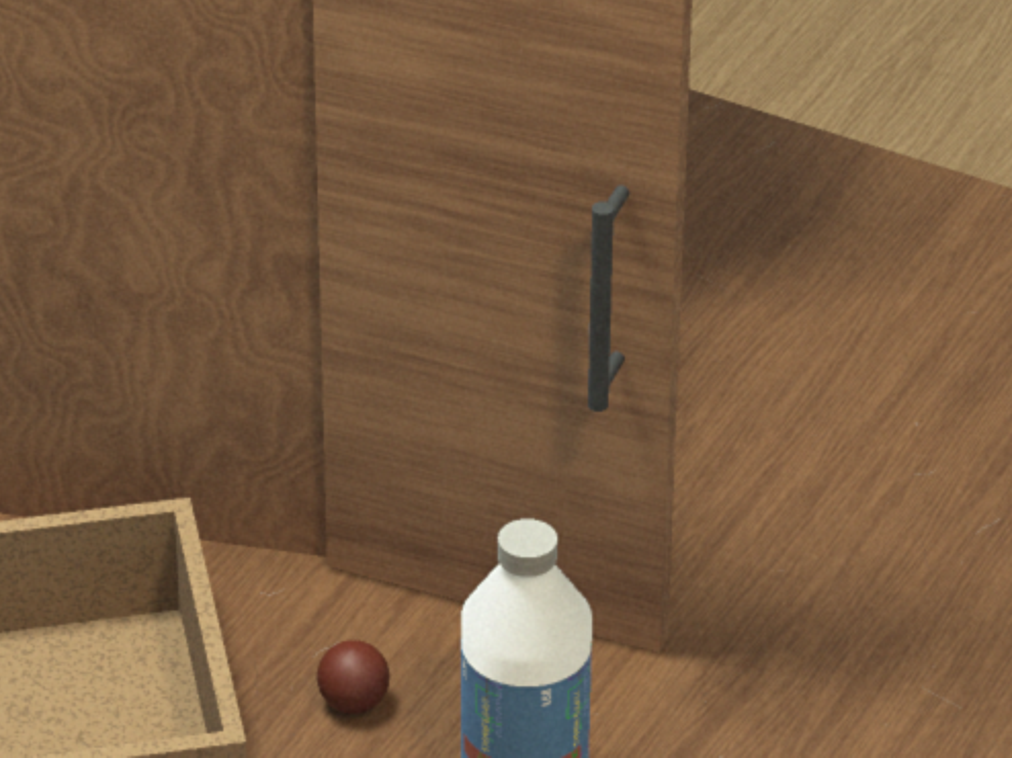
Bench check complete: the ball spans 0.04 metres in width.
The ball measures 0.04 metres across.
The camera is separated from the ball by 2.45 metres.
